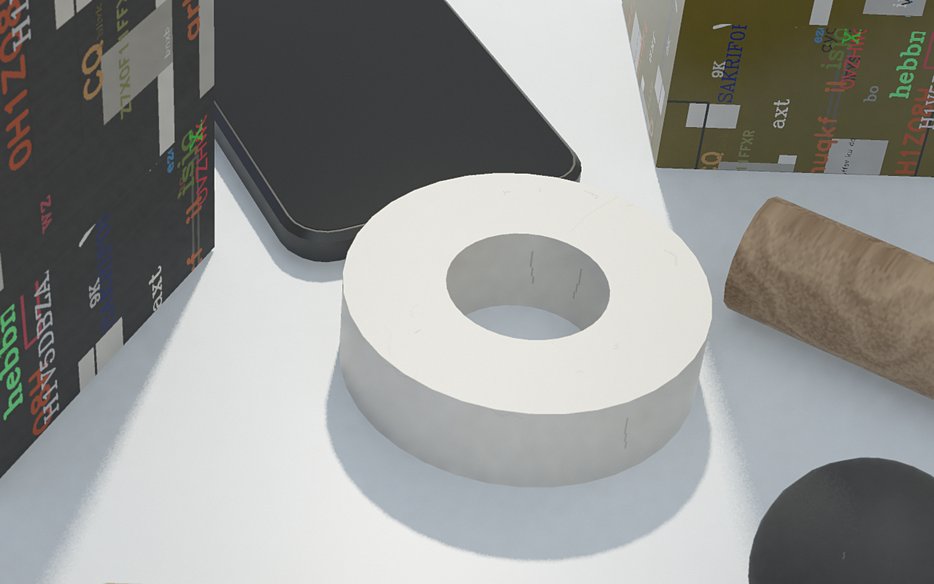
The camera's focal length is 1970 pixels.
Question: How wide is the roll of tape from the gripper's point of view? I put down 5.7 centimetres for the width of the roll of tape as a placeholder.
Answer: Approximately 6.9 centimetres

